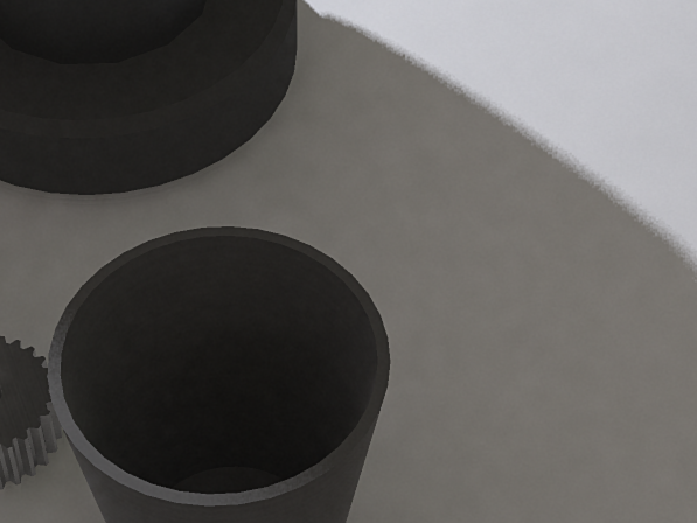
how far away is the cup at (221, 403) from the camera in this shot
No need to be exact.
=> 18 inches.
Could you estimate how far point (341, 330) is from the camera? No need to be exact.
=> 17 inches.
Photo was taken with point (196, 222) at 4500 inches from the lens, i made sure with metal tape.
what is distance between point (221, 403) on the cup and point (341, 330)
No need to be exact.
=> 2 inches.
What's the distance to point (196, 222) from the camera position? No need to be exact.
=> About 21 inches, going by the photo. Is 4500 inches a typo?
